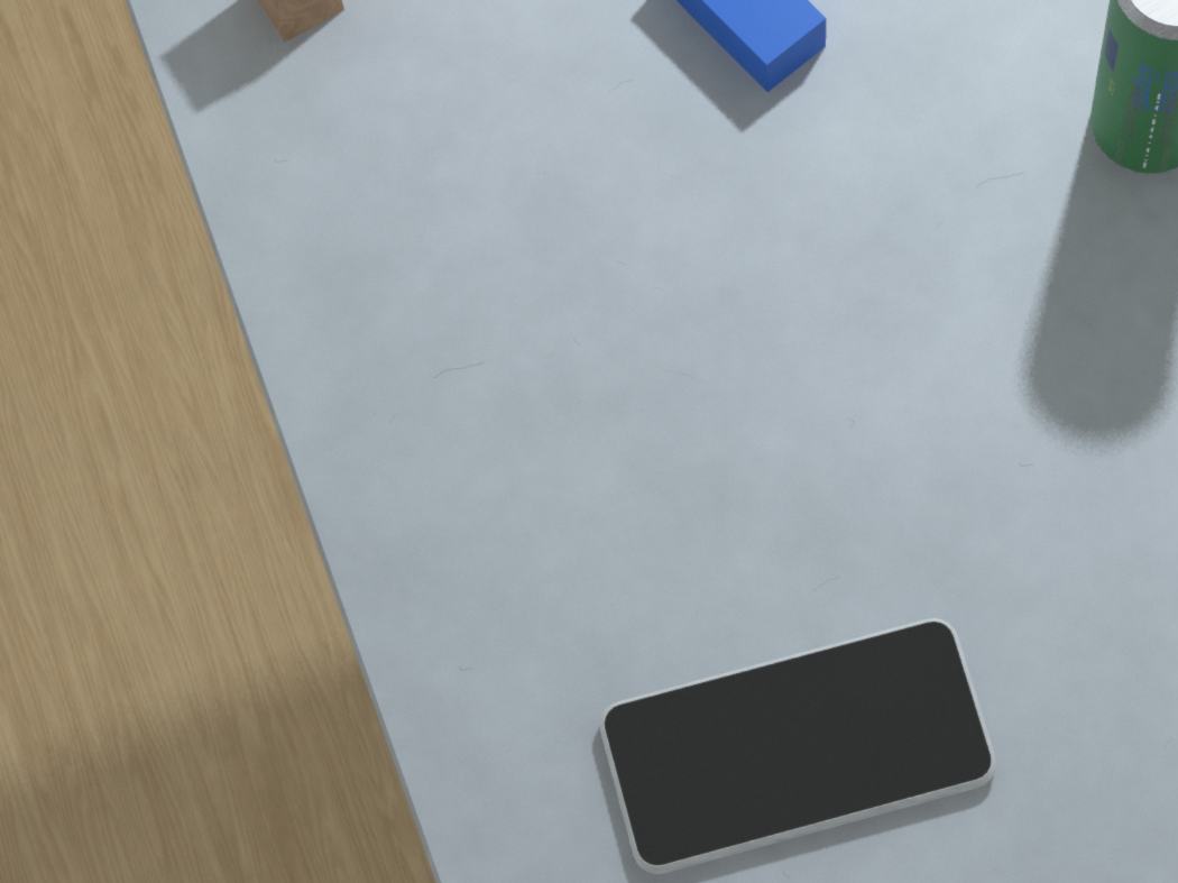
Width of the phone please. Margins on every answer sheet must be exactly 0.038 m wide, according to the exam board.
Around 0.08 m, I'd say.
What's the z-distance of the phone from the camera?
Maybe 1.39 m.
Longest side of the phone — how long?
That's around 0.16 m.
